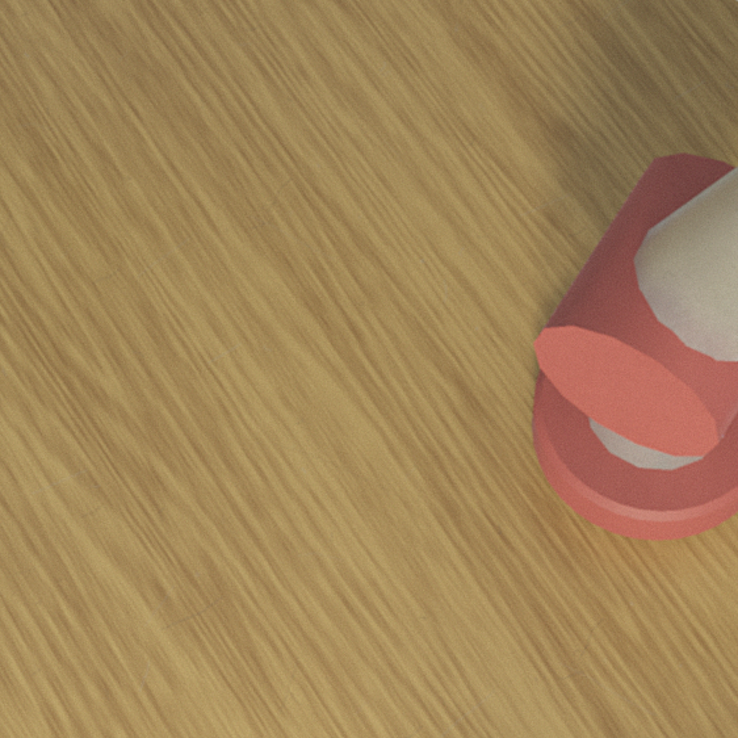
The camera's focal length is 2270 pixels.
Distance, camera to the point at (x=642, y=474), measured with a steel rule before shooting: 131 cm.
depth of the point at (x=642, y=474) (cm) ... 131
